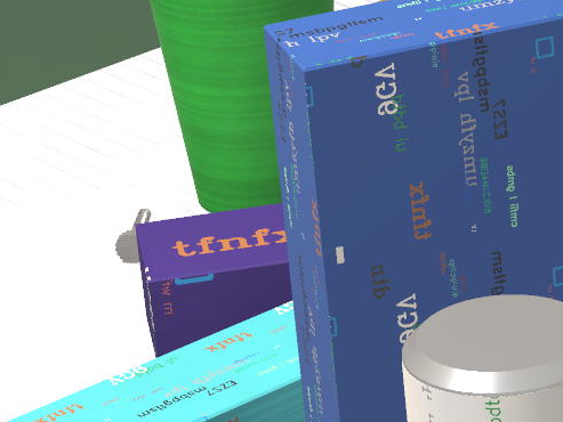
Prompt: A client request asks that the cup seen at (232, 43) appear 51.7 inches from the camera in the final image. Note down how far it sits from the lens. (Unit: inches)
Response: 51.4 inches

